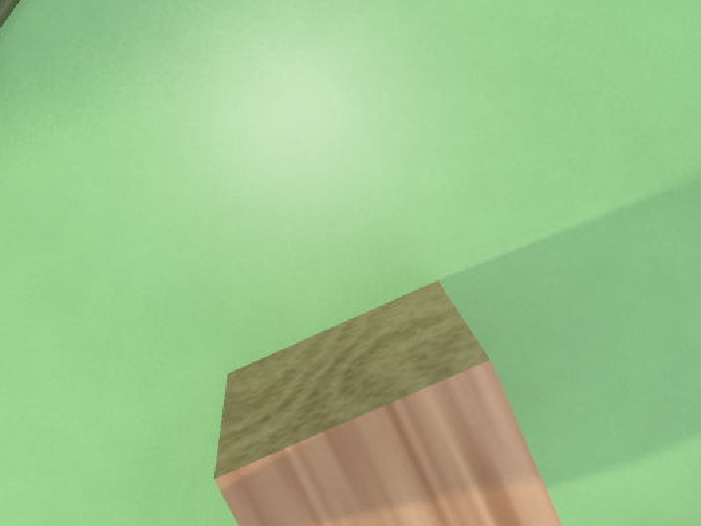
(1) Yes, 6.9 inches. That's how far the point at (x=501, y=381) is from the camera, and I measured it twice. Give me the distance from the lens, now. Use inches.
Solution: 6.9 inches
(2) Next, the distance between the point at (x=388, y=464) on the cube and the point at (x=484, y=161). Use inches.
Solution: 2.3 inches
